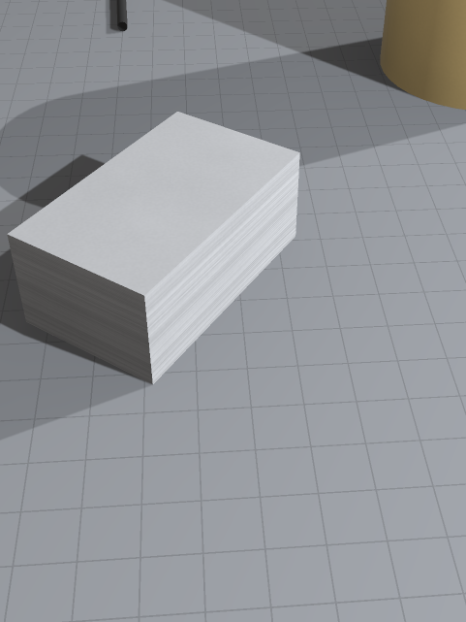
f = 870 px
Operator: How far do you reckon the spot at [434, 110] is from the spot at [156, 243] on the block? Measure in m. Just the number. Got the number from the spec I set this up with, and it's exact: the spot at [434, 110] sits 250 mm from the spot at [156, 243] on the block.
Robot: 0.25
